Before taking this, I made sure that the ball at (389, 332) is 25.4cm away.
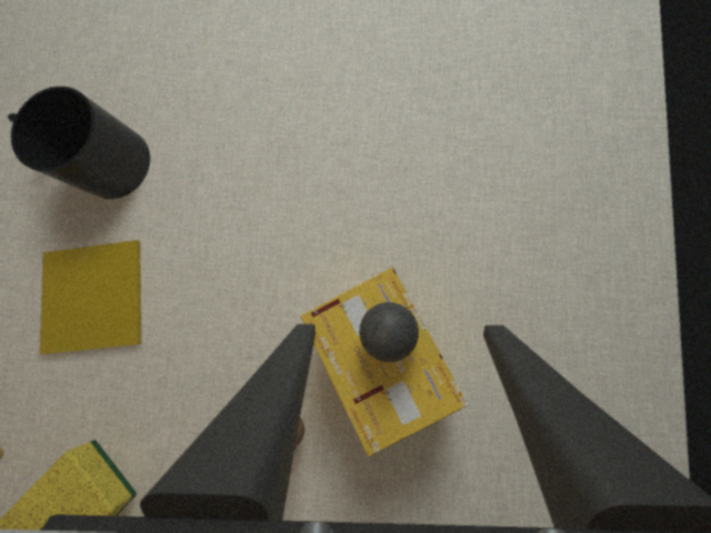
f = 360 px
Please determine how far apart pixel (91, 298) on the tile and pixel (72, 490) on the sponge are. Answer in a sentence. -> It comes to 20.3cm.
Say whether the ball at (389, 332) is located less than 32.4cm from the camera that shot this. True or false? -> true
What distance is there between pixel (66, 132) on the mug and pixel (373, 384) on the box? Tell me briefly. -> Straight line: 46.7cm.
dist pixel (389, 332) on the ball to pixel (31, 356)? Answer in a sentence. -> I get 45.8cm.
